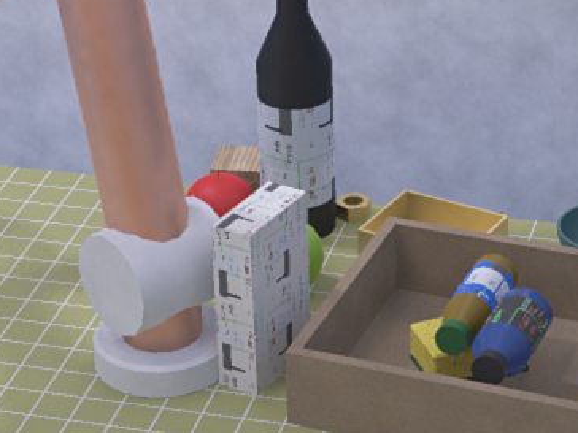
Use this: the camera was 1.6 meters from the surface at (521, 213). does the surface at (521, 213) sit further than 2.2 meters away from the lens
No.
